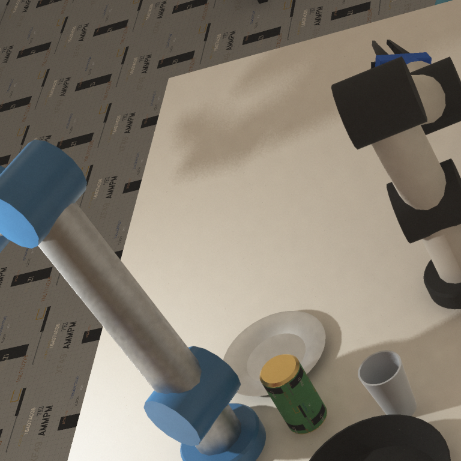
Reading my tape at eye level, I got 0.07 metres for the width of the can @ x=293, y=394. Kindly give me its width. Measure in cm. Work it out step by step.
True size = 7.0 cm (given)
Answer: 7.0 cm
